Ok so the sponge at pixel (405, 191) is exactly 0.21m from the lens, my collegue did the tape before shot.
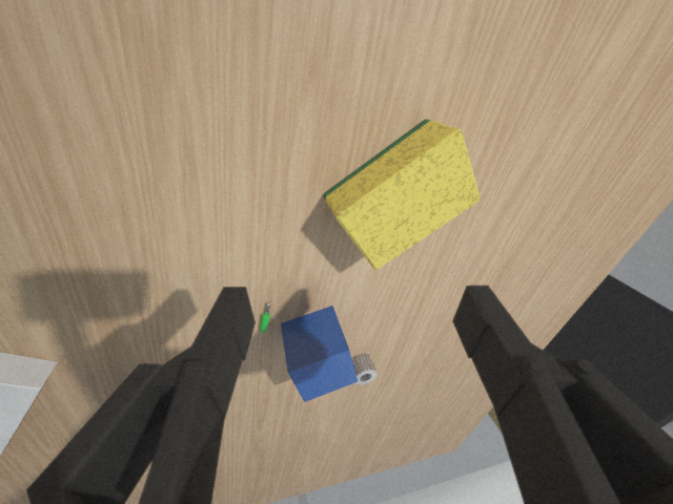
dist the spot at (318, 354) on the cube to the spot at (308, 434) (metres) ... 0.305
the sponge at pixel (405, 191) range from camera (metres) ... 0.21
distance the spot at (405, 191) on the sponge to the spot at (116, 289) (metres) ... 0.257
